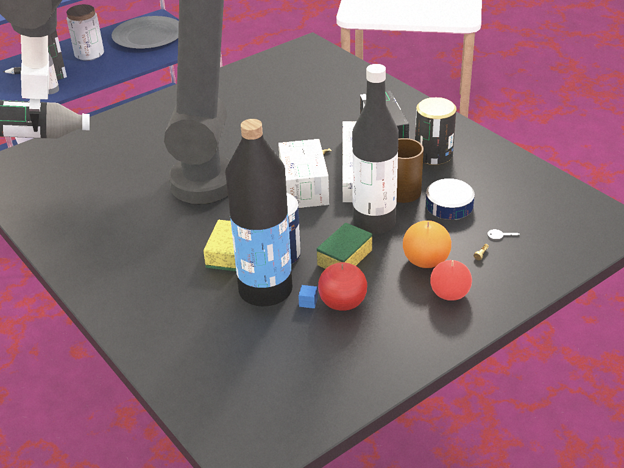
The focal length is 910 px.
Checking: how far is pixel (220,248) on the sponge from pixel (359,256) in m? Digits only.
0.23
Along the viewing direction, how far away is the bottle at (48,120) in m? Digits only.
1.63
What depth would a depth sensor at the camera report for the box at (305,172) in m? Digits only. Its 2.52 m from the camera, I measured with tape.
2.52
